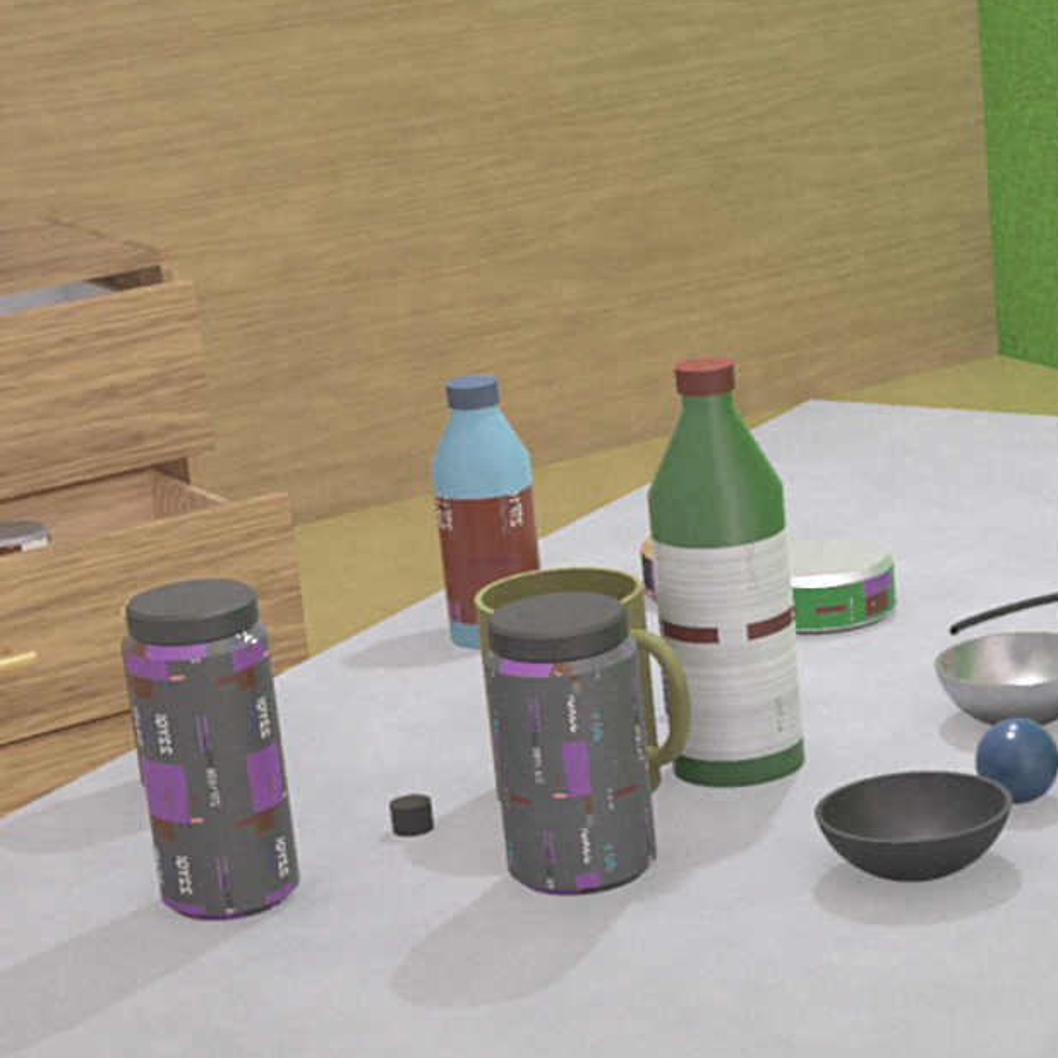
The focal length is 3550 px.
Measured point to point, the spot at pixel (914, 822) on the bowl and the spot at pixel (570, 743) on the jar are 0.6 feet apart.
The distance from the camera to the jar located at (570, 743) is 5.5 feet.
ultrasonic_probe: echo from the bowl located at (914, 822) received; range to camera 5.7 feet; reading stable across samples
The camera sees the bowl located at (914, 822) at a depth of 5.7 feet.
